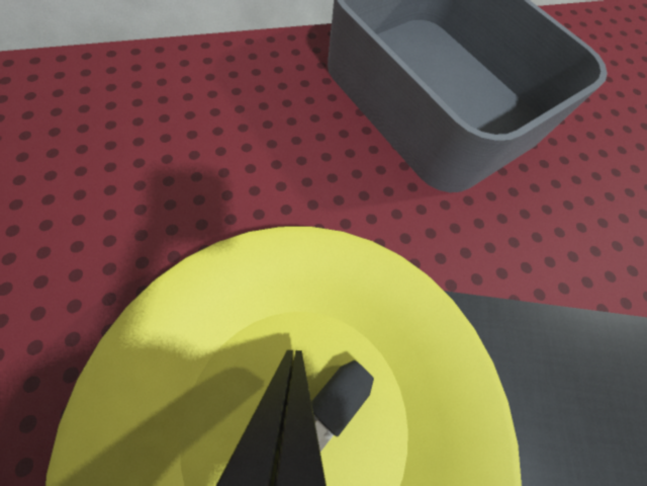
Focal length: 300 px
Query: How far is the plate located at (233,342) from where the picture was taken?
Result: It's about 134 mm away.
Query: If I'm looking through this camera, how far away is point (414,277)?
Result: It's 134 mm away.
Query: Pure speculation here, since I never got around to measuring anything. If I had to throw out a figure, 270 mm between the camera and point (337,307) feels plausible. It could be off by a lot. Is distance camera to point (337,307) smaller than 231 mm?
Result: Yes.
